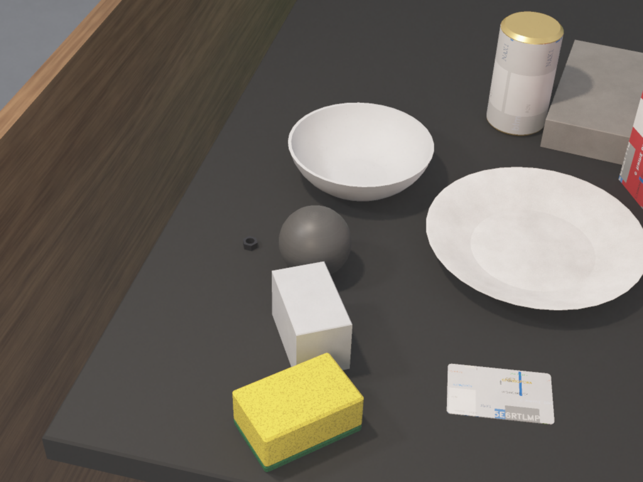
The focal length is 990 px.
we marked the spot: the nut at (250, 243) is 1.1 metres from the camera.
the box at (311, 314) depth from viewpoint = 0.929 metres.
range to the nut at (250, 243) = 1.1 metres.
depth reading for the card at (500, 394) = 0.941 metres.
